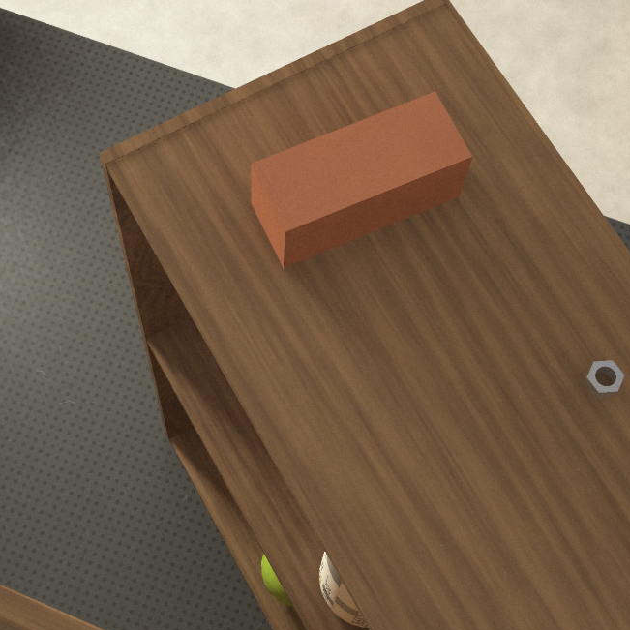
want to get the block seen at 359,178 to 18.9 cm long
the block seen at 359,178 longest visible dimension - 10.7 cm
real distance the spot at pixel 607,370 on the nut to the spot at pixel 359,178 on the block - 15.3 cm
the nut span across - 1.8 cm
